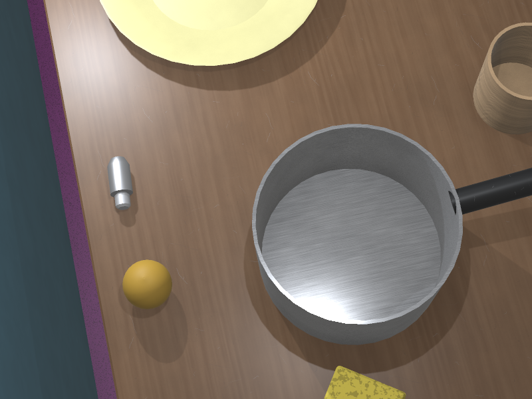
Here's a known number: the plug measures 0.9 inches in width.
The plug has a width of 0.9 inches.
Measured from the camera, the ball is 39.9 inches away.
